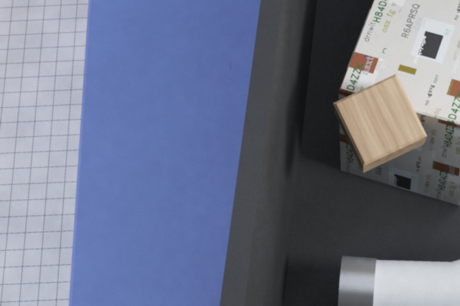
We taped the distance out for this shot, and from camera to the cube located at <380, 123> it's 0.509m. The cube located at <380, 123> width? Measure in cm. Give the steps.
Distance = 50.9 cm, as given
Edges: (347, 138), (413, 107)
Size in the image = √((413 - 347)² + (138 - 107)²) = 73 px
Focal length ≈ 1240 px
True size = distance × size in the image / focal length = 50.9 × 73 / 1240 = 3.0 cm
